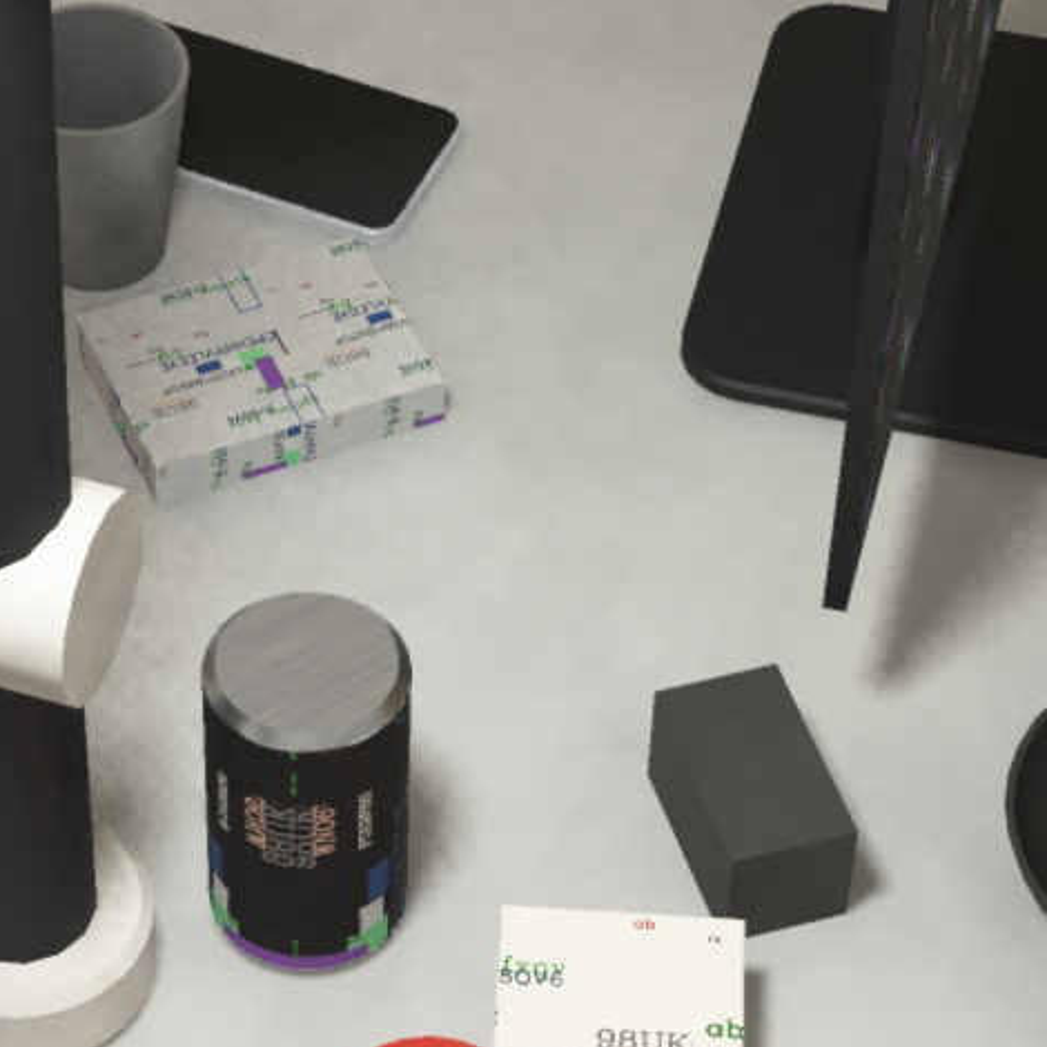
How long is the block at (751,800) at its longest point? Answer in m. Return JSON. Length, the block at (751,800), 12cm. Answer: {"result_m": 0.12}
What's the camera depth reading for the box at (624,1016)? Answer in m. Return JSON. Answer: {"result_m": 1.9}
